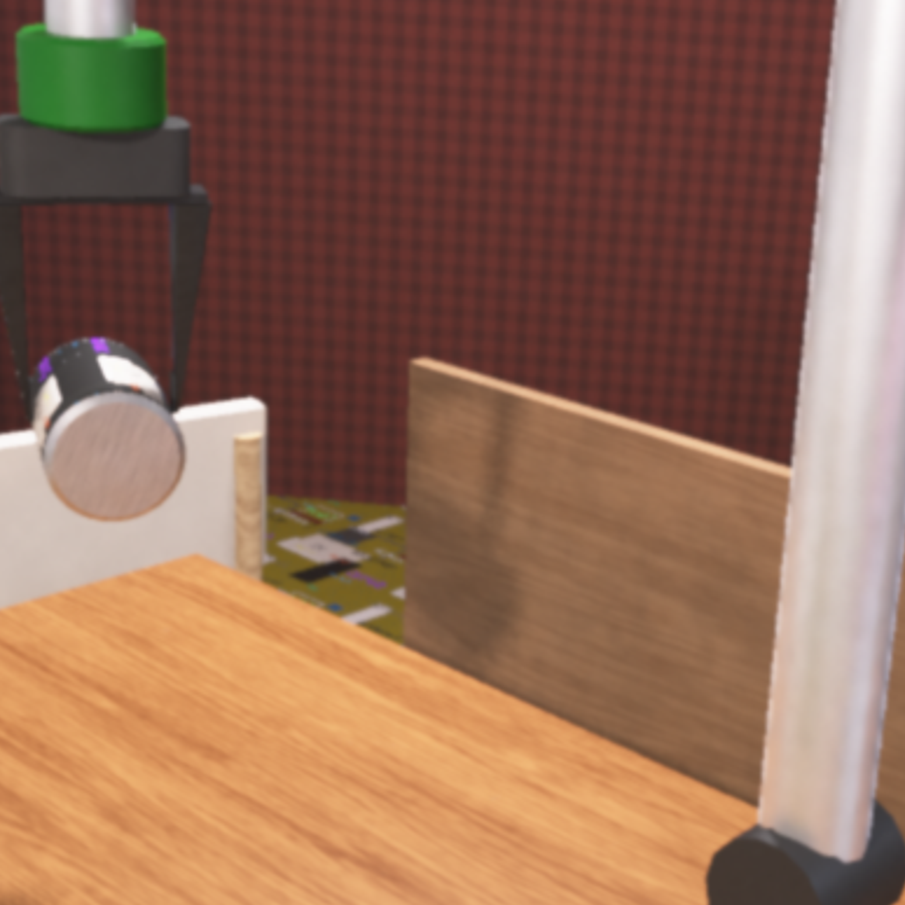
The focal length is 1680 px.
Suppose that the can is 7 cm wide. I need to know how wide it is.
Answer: 7 cm
